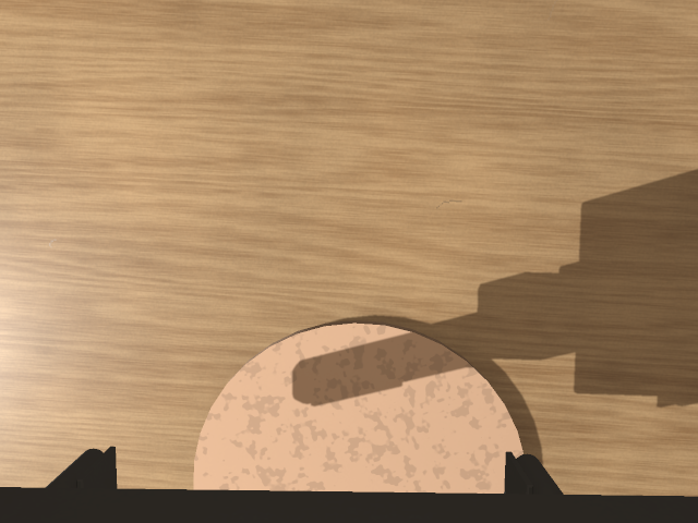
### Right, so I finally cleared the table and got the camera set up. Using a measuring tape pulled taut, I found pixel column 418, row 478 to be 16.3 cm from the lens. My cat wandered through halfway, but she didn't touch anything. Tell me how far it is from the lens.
16.3 cm

